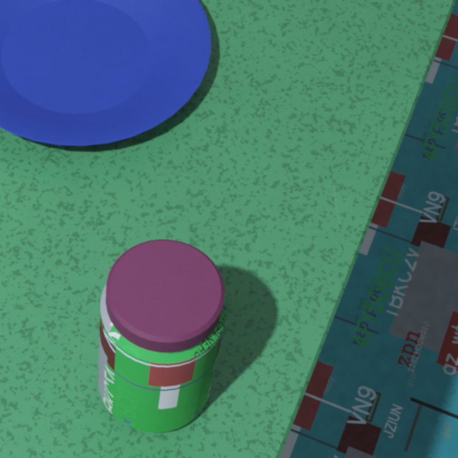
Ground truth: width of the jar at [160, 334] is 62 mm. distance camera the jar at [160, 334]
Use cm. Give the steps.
Actual size ≈ 6.2 cm, as given
Edge pixels: (100, 333), (221, 337)
Size in pixels = √((221 − 100)² + (337 − 333)²) = 121 px
Focal length ≈ 1210 px
Depth = focal length × actual size / size in pixels = 1210 × 6.2 / 121 = 62.0 cm
